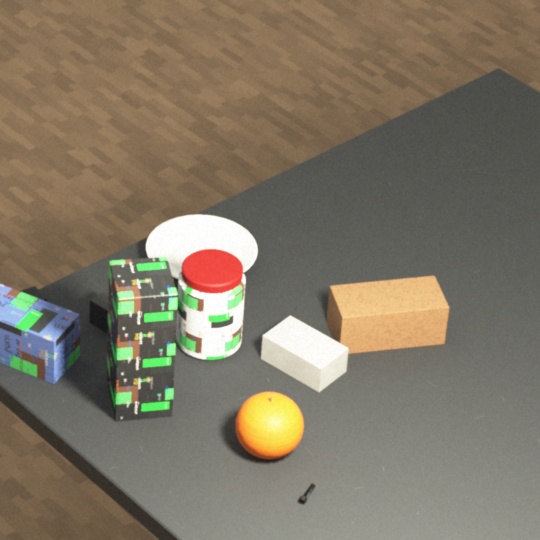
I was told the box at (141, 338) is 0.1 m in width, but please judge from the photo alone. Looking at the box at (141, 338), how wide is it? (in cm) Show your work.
Distance from the camera ≈ 286.6 cm
Edges: (107, 338), (174, 339)
Size in pixels = √((174 − 107)² + (339 − 338)²) = 67 px
Focal length ≈ 2380 px
Physical size = distance from the camera × size in pixels / focal length = 286.6 × 67 / 2380 = 8.1 cm
